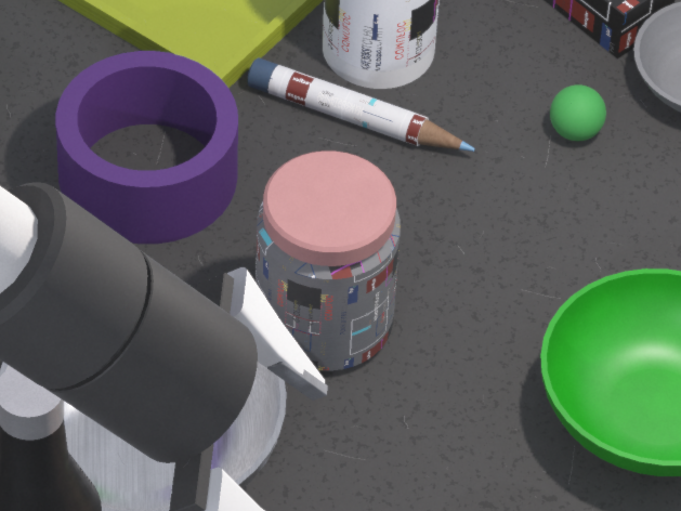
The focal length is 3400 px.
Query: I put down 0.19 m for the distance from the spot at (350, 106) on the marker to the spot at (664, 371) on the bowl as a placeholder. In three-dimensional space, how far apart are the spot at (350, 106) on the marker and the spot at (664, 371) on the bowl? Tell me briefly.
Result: Approximately 0.24 m.
